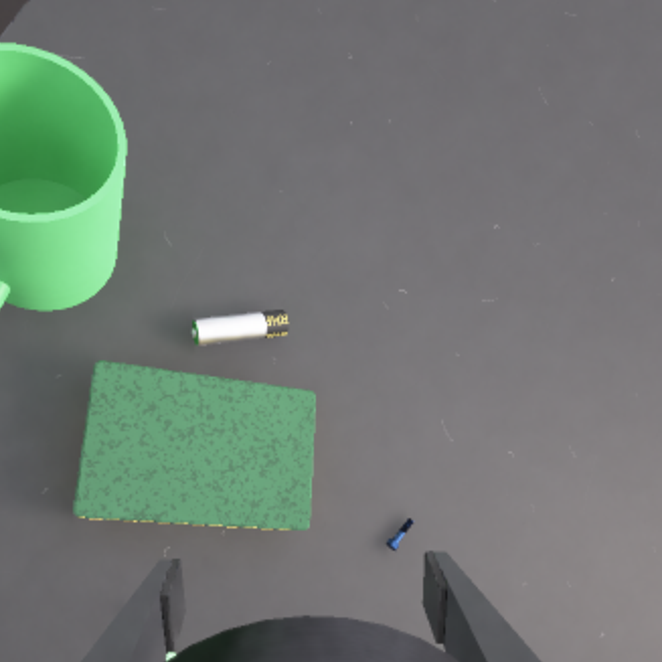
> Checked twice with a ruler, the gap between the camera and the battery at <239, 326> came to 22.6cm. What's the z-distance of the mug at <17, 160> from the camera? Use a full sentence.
The mug at <17, 160> sits 20.9cm from the camera.
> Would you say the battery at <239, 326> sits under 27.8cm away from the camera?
Yes.
